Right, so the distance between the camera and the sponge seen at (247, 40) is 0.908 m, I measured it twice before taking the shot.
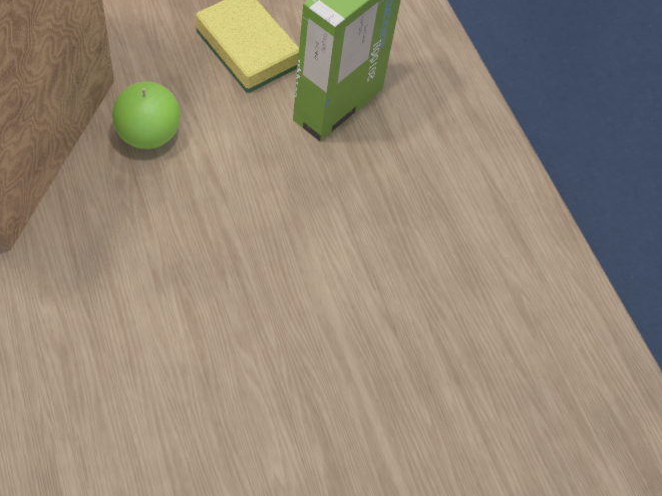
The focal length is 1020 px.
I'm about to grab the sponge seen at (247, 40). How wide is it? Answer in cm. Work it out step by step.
Distance ≈ 90.8 cm (given)
Opposite edges: (221, 61), (273, 19)
Span in the image = √((273 − 221)² + (61 − 19)²) = 67 px
Physical span = distance × span in the image ÷ focal length = 90.8 × 67 ÷ 1020 = 6.0 cm
